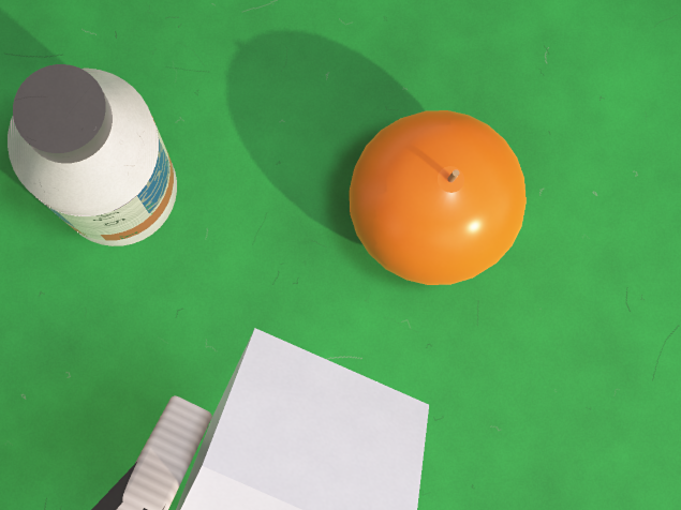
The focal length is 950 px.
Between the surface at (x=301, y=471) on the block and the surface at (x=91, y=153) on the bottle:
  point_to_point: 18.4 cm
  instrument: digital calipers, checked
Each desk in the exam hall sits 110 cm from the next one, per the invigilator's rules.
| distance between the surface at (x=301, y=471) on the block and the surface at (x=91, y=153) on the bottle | 18.4 cm |
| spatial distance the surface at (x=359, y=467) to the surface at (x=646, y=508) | 28.6 cm |
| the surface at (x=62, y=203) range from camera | 35.4 cm |
